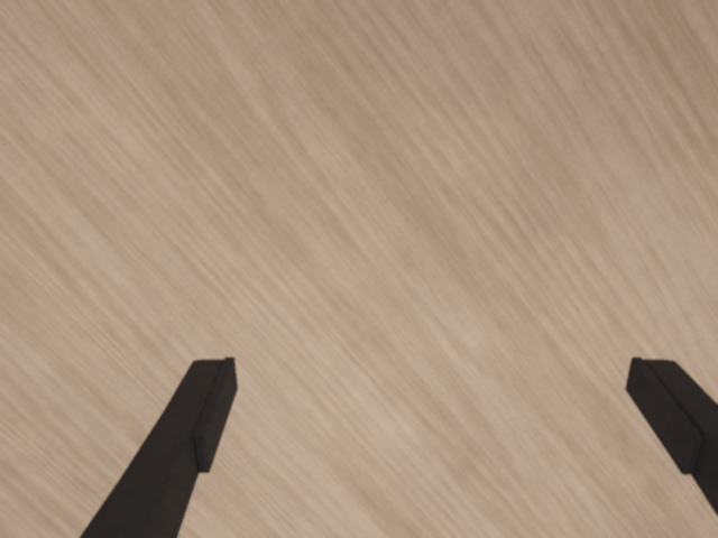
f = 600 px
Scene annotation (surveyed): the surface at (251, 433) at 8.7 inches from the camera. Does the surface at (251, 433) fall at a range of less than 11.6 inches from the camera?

yes

